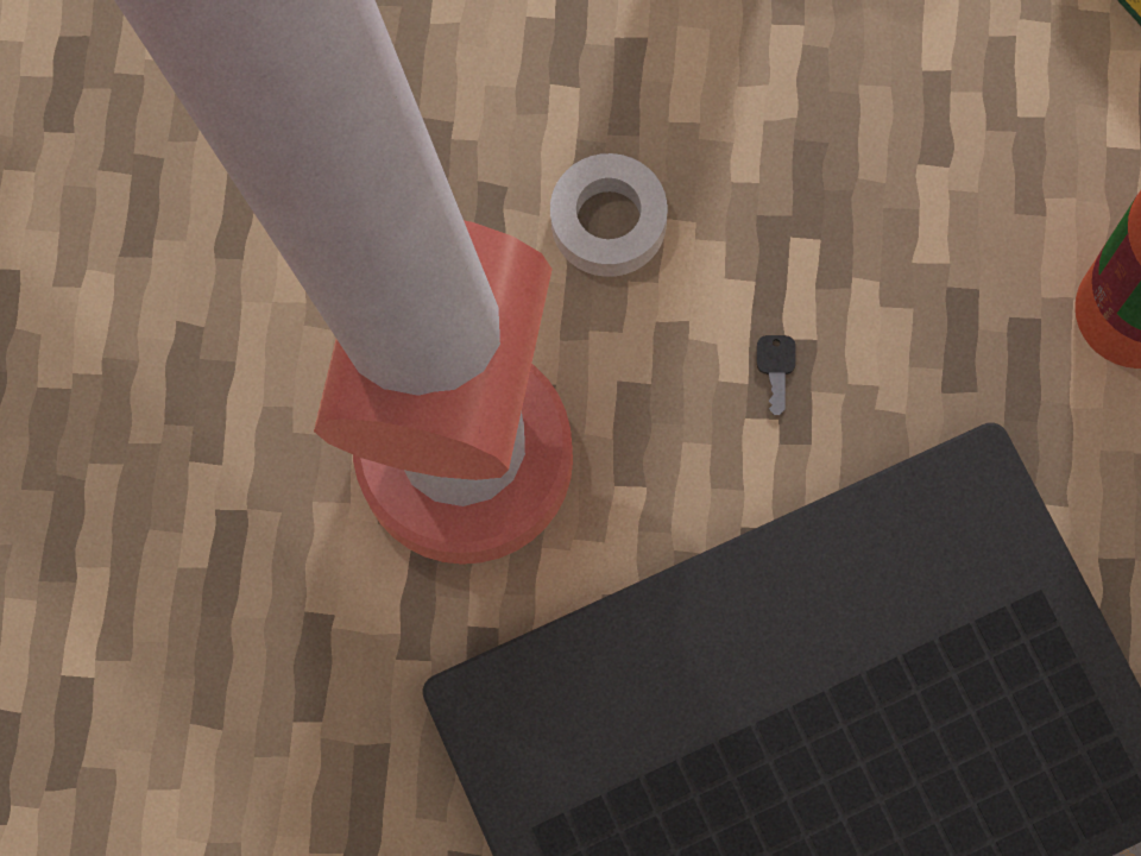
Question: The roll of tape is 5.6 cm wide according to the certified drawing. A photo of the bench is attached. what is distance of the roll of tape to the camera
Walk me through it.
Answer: Real size ≈ 5.6 cm, as given
Edges: (550, 215), (666, 215)
Apparent size = 666 − 550 = 116 px
Focal length ≈ 2160 px
Distance = focal length × real size / apparent size = 2160 × 5.6 / 116 = 104.3 cm
